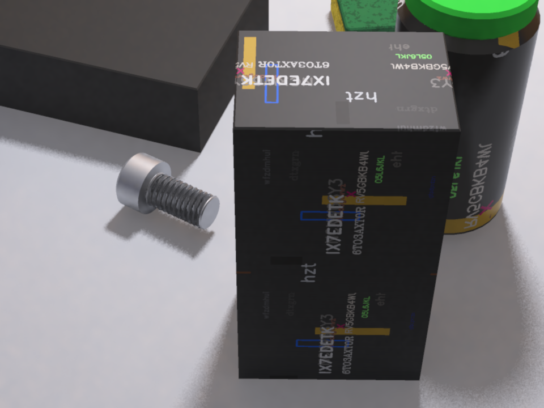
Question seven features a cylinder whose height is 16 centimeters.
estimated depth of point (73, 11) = 68 centimeters
